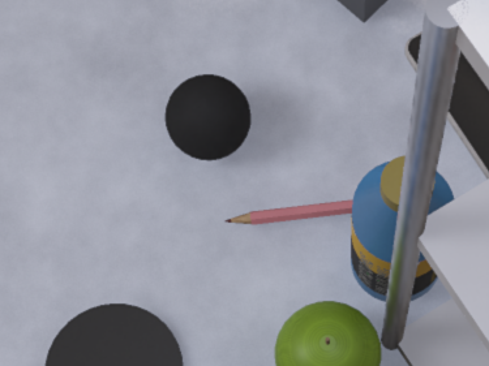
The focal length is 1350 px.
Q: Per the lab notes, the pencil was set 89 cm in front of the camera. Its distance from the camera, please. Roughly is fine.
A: 89 cm
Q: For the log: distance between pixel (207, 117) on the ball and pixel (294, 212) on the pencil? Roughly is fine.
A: Approx. 9 cm
